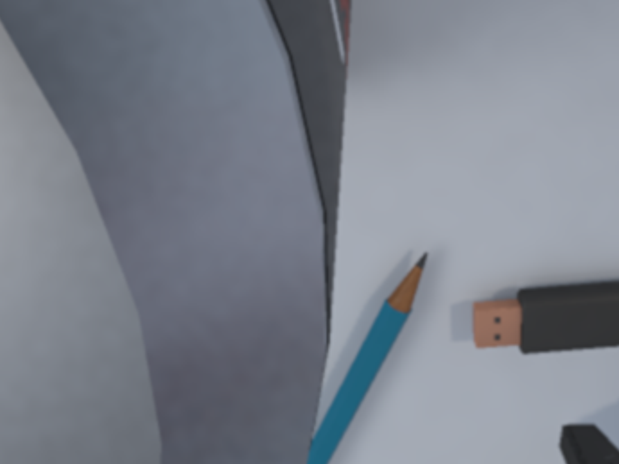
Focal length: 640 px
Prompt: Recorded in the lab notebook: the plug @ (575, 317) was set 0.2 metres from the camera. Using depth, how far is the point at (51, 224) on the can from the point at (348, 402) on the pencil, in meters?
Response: 0.213

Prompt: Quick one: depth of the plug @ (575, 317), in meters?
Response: 0.2

